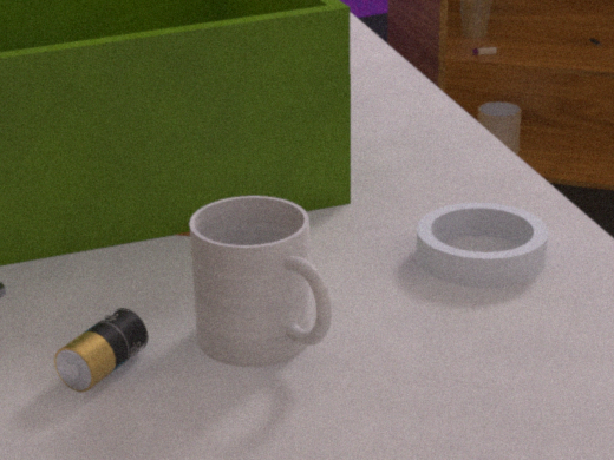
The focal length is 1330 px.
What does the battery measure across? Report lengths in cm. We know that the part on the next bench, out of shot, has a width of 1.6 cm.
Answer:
about 3.2 cm
